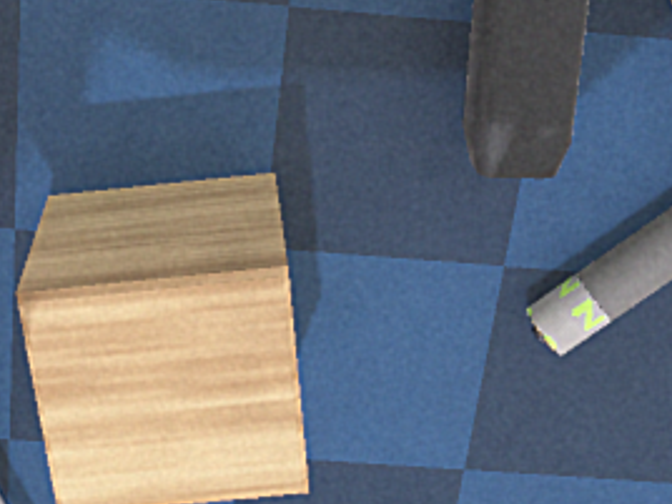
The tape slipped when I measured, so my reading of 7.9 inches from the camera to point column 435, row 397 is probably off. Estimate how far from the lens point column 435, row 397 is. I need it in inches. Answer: 9.3 inches
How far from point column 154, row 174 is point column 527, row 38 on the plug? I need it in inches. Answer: 2.7 inches
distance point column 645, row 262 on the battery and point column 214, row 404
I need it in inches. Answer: 3.3 inches
